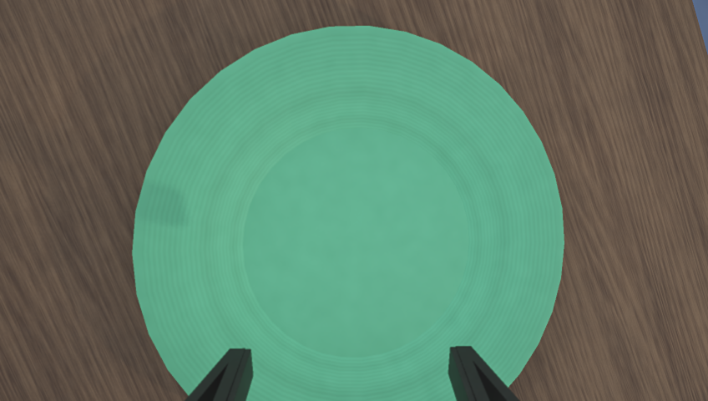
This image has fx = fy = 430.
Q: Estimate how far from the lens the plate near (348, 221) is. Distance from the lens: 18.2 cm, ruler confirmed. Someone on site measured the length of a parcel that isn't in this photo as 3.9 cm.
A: 18.2 cm
